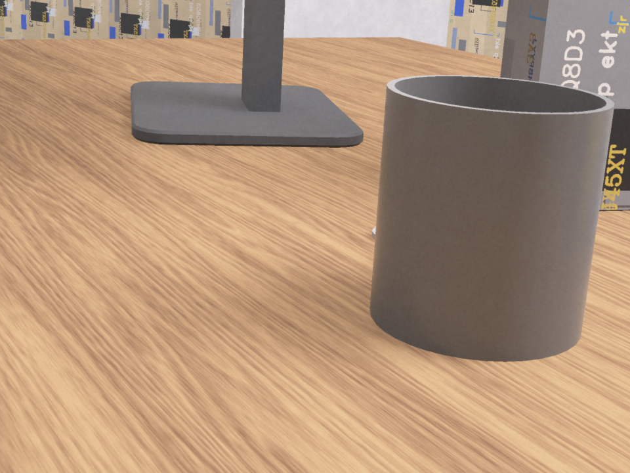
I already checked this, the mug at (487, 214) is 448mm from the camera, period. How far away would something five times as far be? 2240mm
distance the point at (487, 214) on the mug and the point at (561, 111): ~104mm
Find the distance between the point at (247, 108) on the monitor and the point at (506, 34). ~319mm
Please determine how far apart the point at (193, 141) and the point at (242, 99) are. ~169mm
